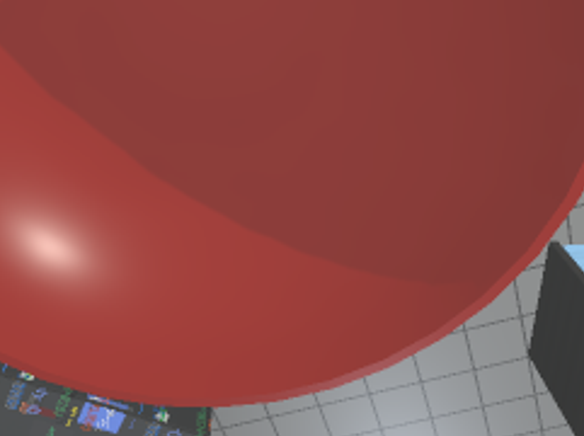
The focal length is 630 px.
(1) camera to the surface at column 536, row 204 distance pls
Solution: roughly 14.8 cm
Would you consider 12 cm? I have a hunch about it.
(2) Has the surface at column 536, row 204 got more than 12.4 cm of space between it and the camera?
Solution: yes
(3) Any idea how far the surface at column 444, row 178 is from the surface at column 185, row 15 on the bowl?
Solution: roughly 8.2 cm
